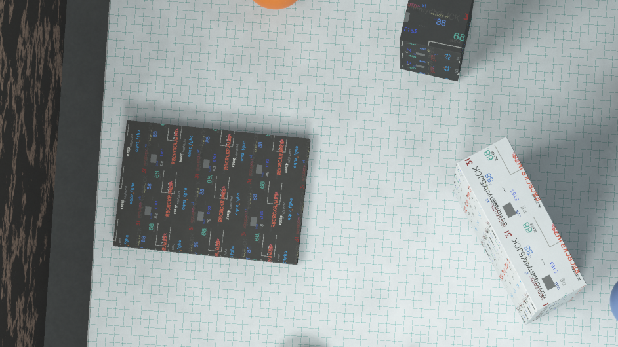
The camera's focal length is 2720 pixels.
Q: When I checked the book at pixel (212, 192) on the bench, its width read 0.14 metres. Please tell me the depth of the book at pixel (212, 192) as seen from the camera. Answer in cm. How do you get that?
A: Actual size = 14.0 cm (your figure)
Opposite edges: (205, 254), (218, 129)
Size in the image = √((218 - 205)² + (254 - 129)²) = 126 px
Distance from the camera = focal length × actual size / size in the image = 2720 × 14.0 / 126 = 302.2 cm
